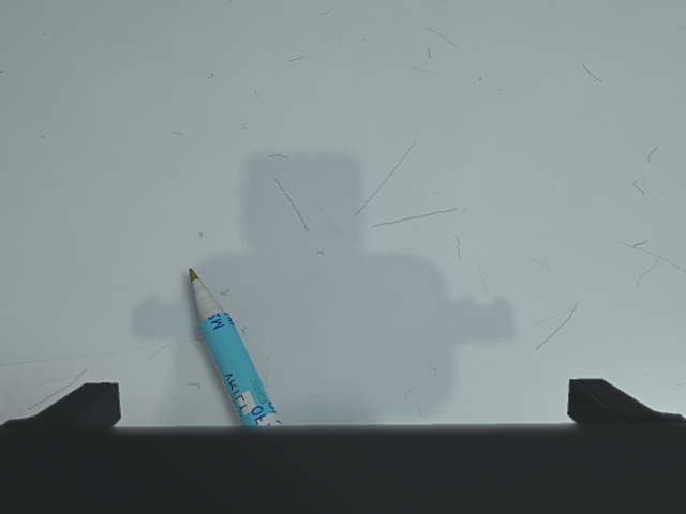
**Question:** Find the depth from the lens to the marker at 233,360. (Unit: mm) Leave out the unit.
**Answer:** 226

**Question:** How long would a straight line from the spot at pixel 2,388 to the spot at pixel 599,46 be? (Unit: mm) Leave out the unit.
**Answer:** 362

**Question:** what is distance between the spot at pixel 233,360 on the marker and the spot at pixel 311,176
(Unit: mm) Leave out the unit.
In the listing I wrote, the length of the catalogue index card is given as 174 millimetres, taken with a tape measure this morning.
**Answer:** 107

